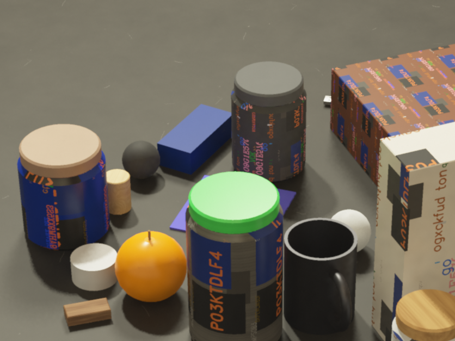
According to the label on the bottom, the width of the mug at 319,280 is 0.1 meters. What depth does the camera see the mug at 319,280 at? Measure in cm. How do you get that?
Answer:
Physical span = 10.0 cm (your figure)
Endpoints: (283, 276), (355, 277)
Apparent span = sqrt((355 - 283)**2 + (277 - 276)**2) = 72 px
Focal length ~ 1660 px
Depth = focal length * physical span / apparent span = 1660 * 10.0 / 72 = 230.6 cm
